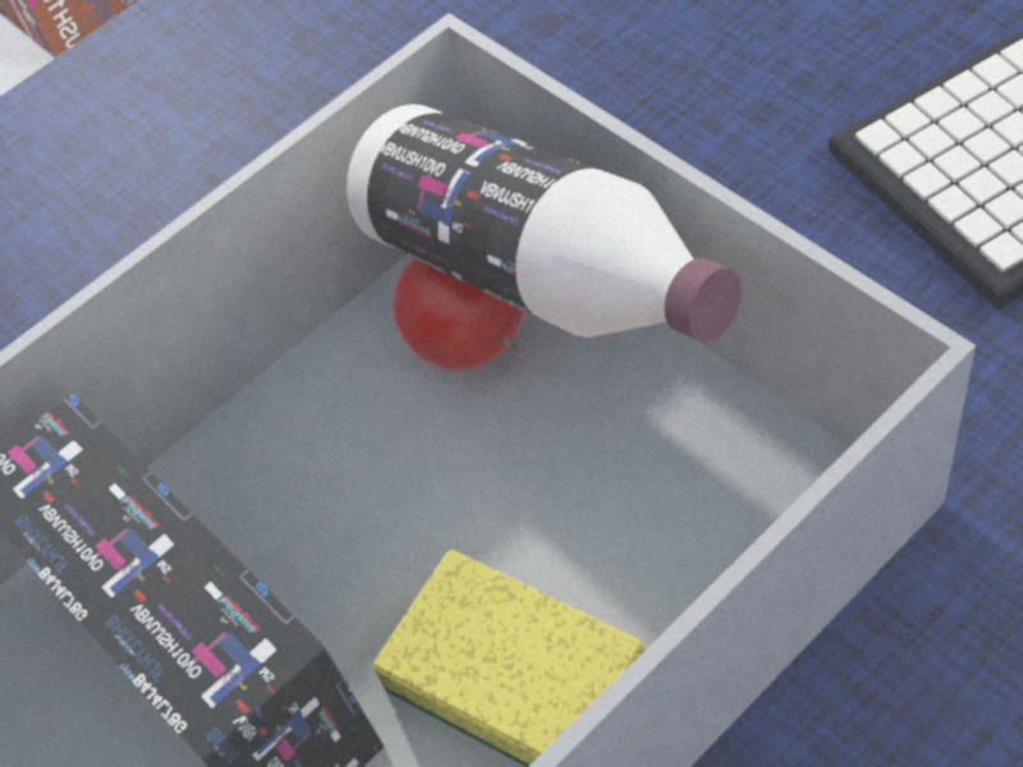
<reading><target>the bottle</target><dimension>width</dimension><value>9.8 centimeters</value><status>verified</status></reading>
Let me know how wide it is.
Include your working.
Real size ≈ 9.8 cm, as given
No estimate is needed, so the answer is 9.8 cm.
